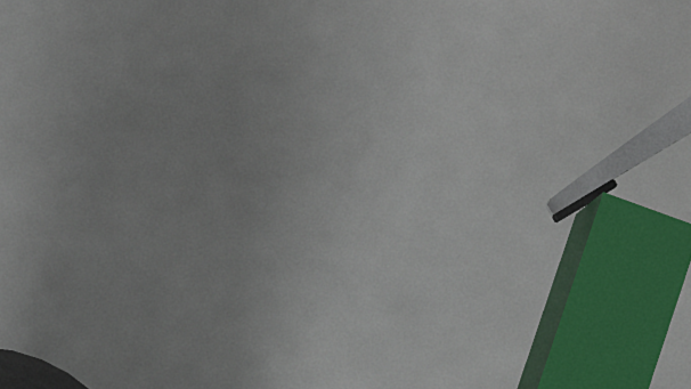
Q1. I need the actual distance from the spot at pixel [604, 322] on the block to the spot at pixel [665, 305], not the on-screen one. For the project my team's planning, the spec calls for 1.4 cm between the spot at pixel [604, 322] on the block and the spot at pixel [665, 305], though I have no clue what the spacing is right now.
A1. 1.8 cm

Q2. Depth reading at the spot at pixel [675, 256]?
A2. 89 cm

